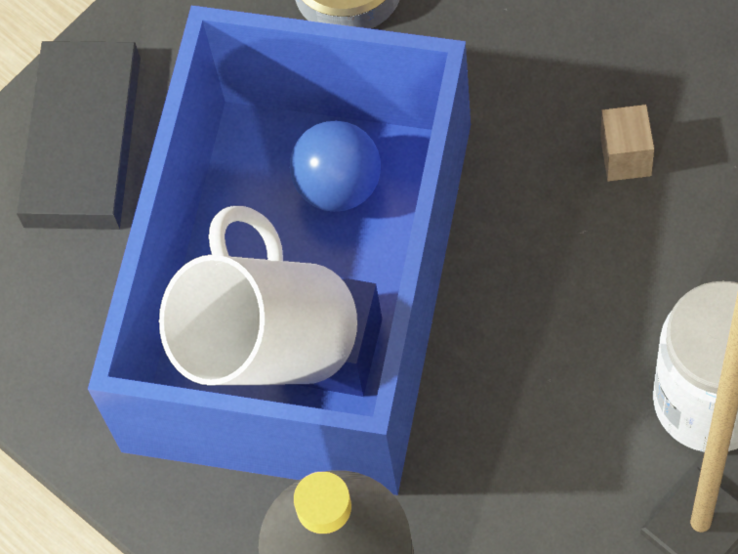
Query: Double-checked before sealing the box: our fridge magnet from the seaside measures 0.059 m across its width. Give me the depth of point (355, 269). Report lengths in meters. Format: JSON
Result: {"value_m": 1.51}
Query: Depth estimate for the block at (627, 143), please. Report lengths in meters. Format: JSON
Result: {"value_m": 1.5}
